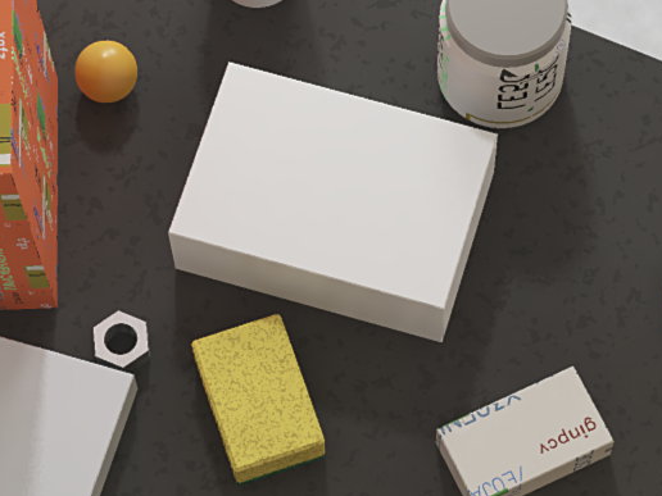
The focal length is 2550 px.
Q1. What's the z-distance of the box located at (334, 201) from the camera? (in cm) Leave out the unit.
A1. 155

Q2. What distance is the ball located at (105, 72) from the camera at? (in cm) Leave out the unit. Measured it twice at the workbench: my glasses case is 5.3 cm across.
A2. 161

